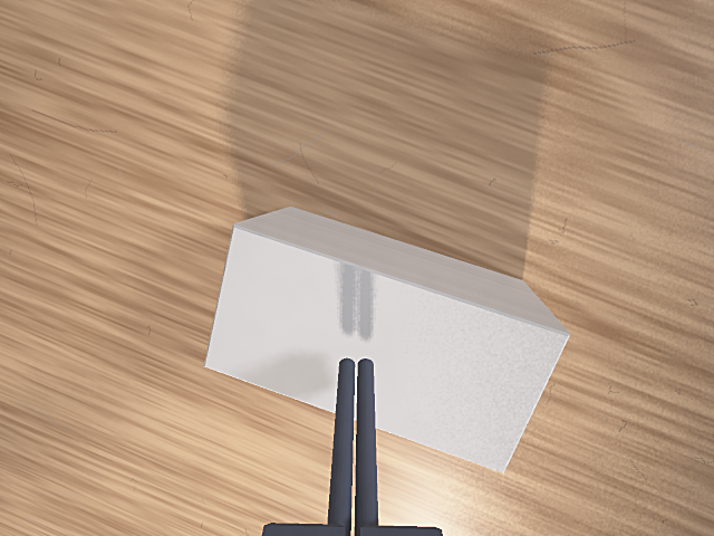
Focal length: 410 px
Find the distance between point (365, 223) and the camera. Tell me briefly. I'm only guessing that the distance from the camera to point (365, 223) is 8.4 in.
That's 6.9 in.
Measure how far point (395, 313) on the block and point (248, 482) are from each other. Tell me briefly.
About 6.1 in.
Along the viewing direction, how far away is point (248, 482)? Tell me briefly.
Approximately 8.6 in.
